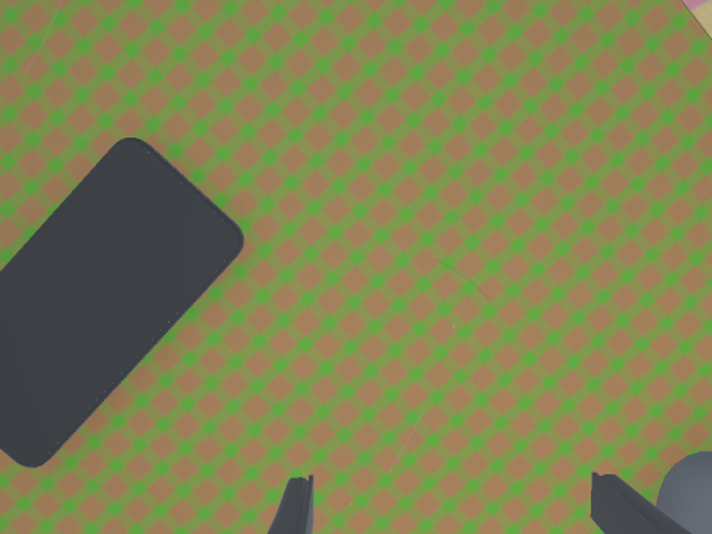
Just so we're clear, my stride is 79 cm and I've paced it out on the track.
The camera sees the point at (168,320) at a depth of 23.6 cm.
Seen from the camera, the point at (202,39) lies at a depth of 23.5 cm.
